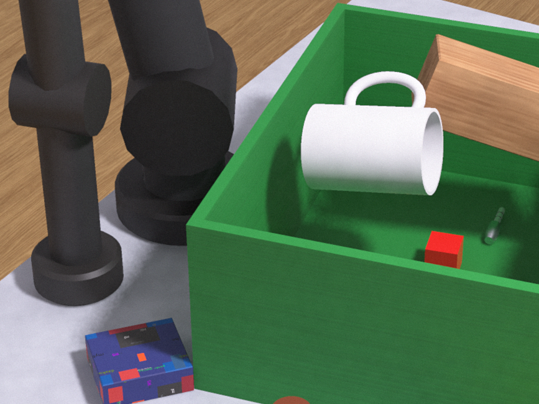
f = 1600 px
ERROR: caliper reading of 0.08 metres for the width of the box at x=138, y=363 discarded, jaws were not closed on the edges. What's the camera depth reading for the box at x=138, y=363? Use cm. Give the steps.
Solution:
Physical span ≈ 8.1 cm
Endpoints: (92, 373), (186, 352)
Span in the image = √((186 - 92)² + (373 - 352)²) = 96 px
Depth = focal length · physical span / span in the image = 1600 · 8.1 / 96 = 135.0 cm
